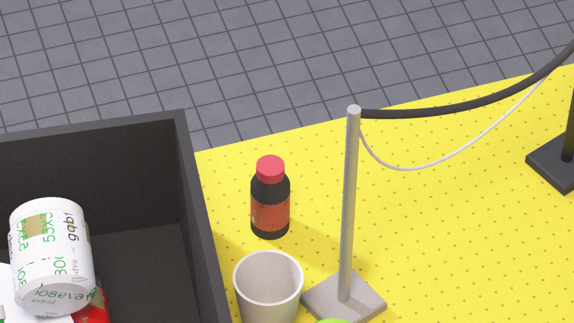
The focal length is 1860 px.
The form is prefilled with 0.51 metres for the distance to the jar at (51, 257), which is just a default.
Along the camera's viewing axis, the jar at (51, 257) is 1.75 metres out.
